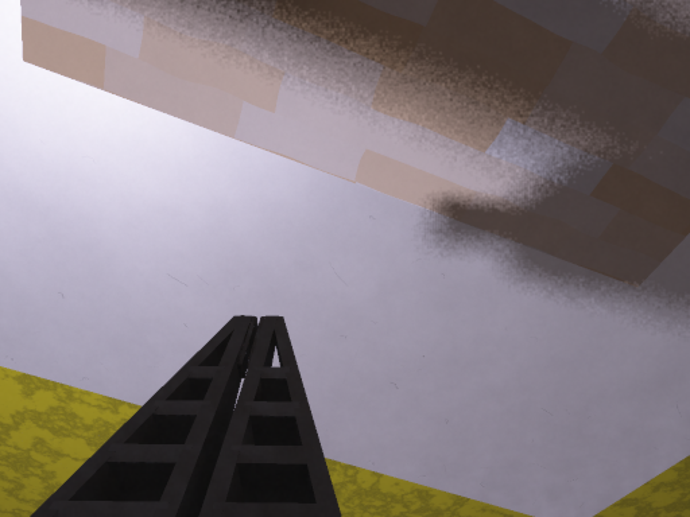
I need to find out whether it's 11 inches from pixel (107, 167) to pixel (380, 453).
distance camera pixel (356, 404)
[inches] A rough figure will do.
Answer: 13
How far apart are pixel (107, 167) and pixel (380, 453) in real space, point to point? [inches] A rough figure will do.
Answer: 13
